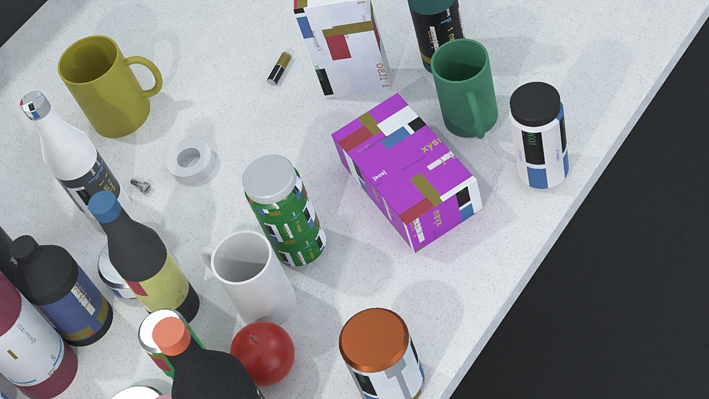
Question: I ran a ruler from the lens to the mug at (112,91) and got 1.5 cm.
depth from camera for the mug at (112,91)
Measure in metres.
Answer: About 1.47 m, going by the photo. Is 1.5 cm a typo?

